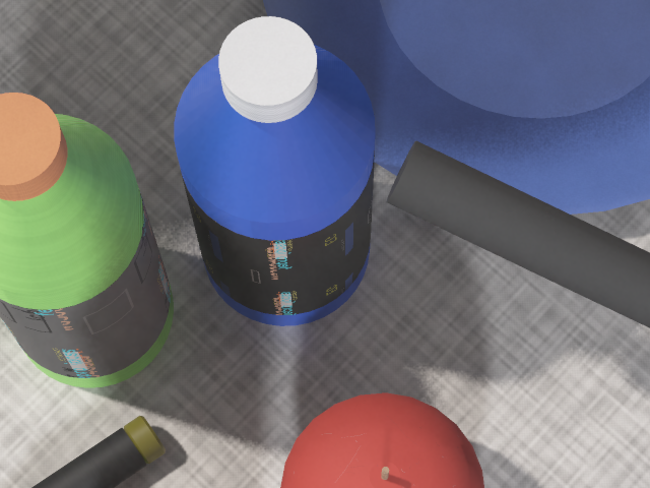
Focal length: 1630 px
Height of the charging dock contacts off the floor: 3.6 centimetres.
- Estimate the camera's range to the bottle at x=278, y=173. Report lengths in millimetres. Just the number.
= 521
